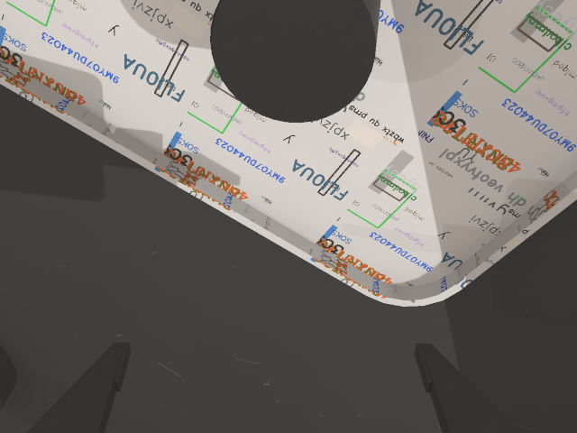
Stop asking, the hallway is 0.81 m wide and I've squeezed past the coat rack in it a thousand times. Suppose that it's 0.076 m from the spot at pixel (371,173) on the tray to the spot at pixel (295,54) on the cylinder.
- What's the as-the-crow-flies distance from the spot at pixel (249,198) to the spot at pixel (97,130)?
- About 0.062 m
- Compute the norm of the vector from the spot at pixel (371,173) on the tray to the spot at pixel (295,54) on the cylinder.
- 0.076 m
